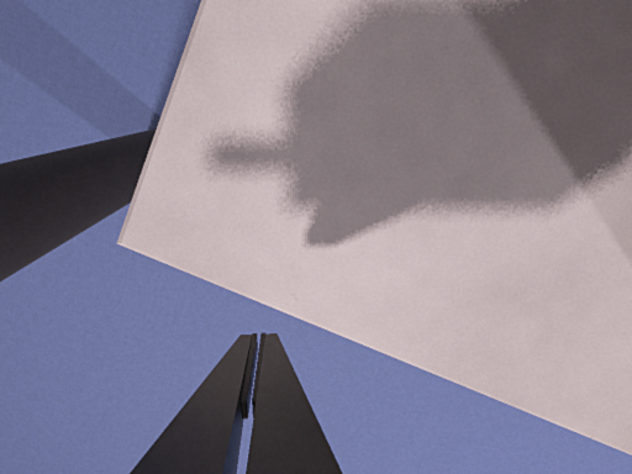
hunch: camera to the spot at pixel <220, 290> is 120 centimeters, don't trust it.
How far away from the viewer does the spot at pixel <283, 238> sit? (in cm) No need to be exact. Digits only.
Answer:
16
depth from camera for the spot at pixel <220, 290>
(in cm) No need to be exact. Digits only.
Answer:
91
